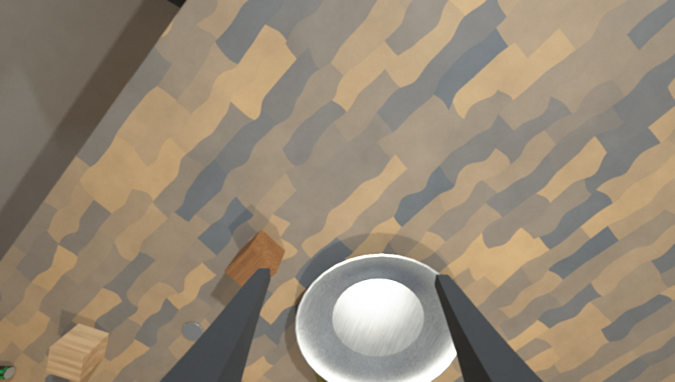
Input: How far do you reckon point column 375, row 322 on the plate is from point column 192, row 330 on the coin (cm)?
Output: 21.9cm.
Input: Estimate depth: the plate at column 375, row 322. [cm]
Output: 34.8cm.
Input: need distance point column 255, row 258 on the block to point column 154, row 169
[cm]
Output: 14.2cm.
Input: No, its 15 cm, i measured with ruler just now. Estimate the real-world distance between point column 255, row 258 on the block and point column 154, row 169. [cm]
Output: 15cm.
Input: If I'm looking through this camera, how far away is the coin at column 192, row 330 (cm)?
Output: 38.3cm.
